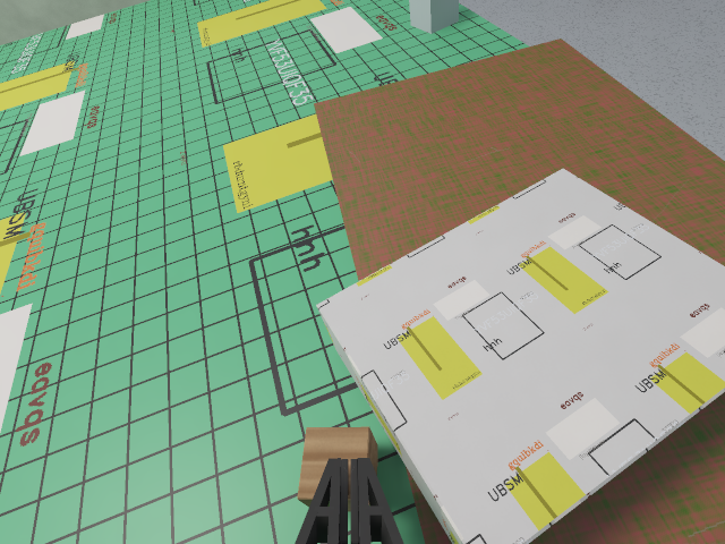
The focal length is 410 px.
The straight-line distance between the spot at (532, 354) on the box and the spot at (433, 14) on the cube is 14.8 inches.
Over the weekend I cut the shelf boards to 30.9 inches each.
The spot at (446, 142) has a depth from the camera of 11.5 inches.
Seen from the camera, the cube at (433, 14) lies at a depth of 15.6 inches.
